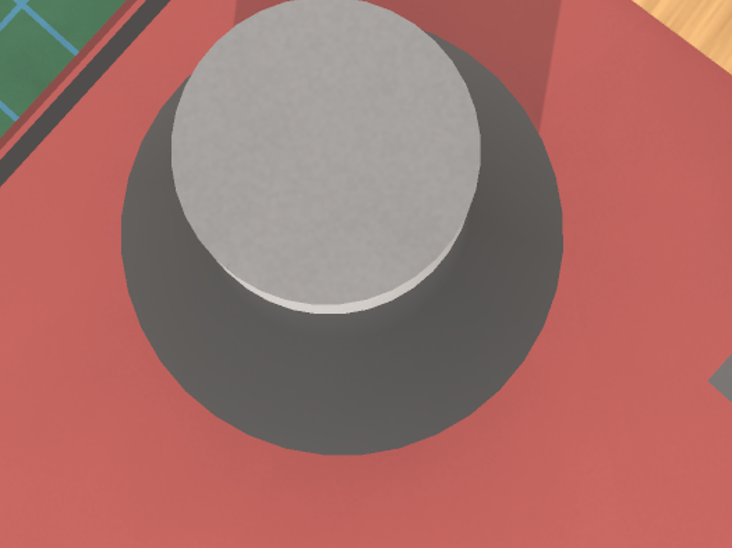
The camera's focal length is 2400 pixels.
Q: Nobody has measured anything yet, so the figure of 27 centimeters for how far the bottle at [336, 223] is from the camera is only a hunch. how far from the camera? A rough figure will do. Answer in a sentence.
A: The distance between the lens and the bottle at [336, 223] is 23 centimeters.
